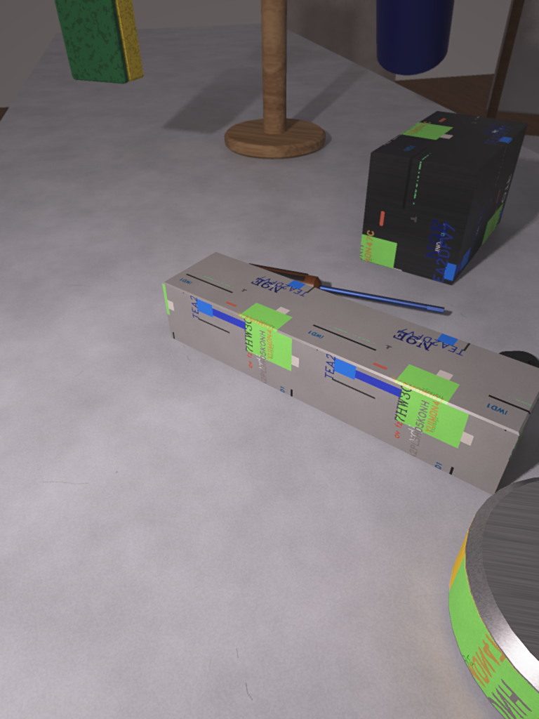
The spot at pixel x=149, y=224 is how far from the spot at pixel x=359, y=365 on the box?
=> 277 millimeters
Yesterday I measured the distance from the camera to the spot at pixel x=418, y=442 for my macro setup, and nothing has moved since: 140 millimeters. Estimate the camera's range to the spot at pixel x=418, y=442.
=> 140 millimeters
